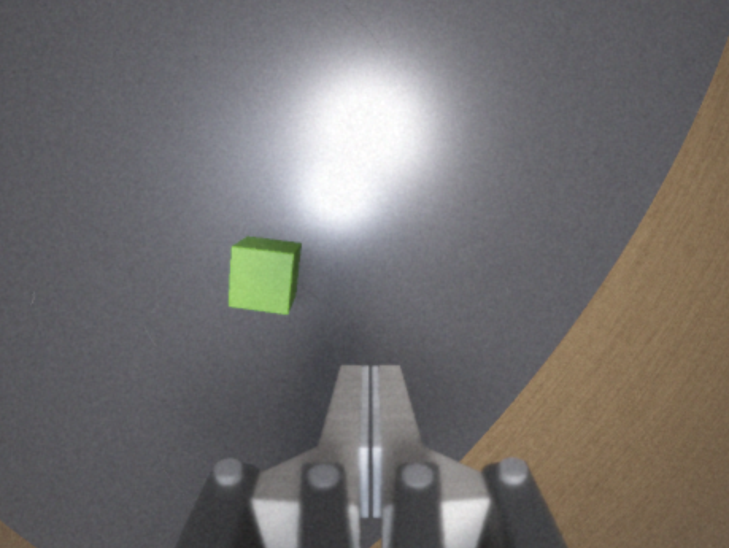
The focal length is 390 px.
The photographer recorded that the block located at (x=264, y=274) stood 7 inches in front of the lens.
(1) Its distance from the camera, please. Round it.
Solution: 7 inches
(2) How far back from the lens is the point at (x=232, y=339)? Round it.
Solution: 9 inches
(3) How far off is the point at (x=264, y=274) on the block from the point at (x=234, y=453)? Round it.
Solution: 6 inches
